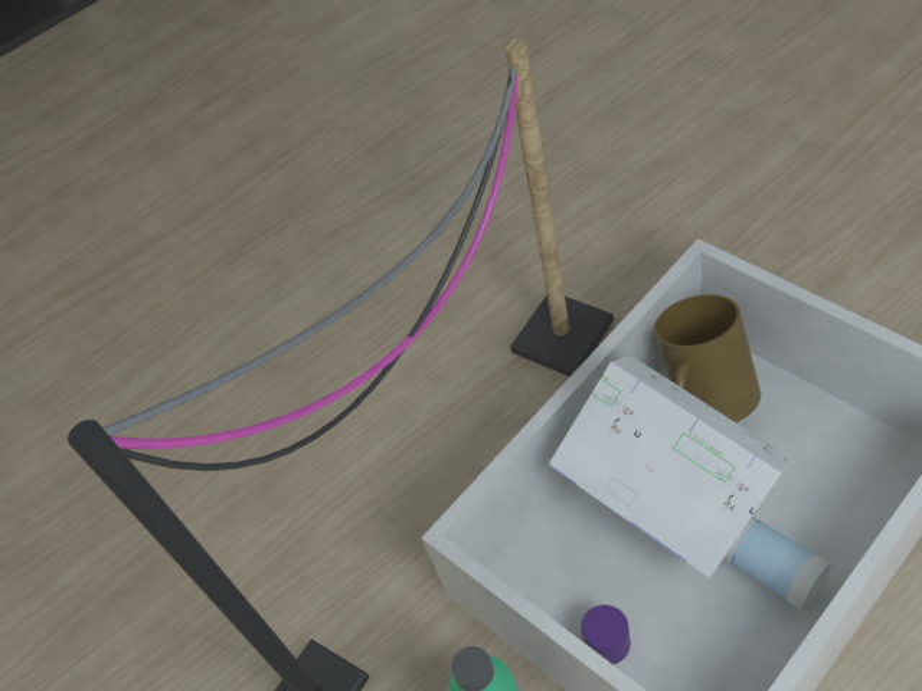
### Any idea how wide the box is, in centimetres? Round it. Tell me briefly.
16 centimeters or so.

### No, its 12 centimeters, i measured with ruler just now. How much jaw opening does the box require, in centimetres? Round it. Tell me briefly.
That's given as 12 centimeters.

